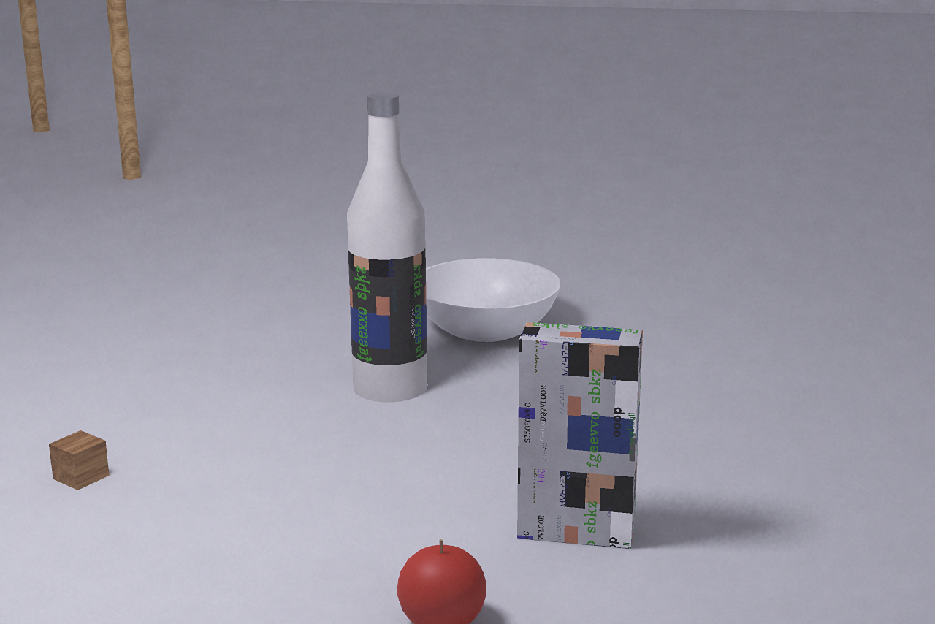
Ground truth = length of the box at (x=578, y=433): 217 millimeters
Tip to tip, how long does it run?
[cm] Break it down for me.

True size ~ 21.7 cm (your figure)
So the length is 21.7 cm.
